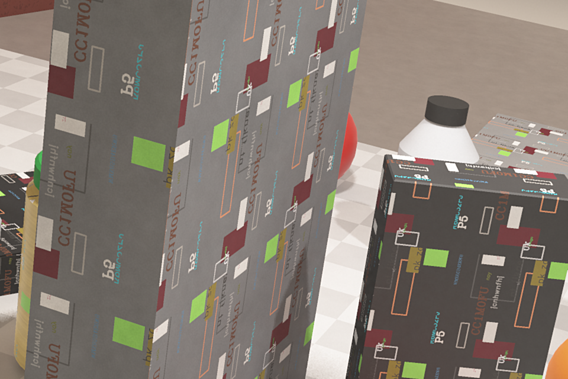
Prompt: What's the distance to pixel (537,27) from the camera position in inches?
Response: 209.2

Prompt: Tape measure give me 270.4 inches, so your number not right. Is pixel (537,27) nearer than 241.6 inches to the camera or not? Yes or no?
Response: No

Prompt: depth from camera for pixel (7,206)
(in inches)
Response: 47.8

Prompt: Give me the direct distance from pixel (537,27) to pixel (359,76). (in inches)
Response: 63.6

